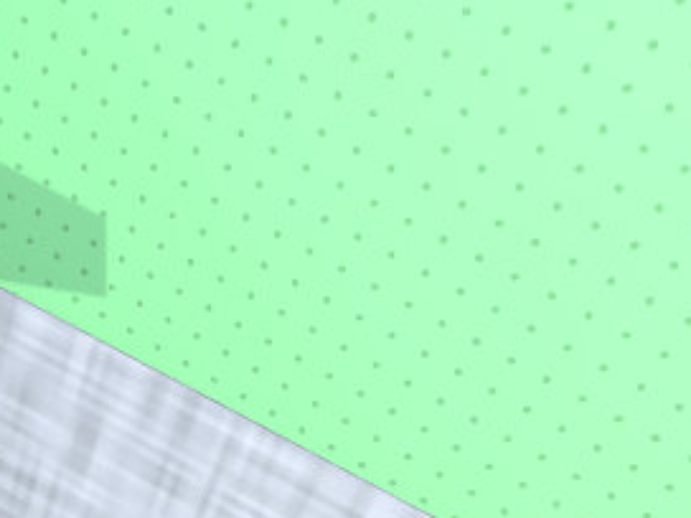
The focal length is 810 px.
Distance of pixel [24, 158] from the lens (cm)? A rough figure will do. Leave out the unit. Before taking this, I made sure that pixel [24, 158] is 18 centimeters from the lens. 18
